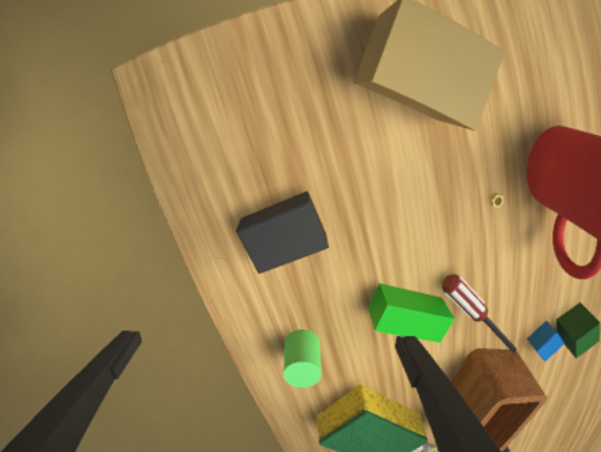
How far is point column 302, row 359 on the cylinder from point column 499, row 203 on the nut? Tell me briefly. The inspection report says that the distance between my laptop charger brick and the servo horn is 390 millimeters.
188 millimeters or so.
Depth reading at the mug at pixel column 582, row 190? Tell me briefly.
167 millimeters from the camera.
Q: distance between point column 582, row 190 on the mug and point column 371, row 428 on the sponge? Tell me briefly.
I'd say 257 millimeters.
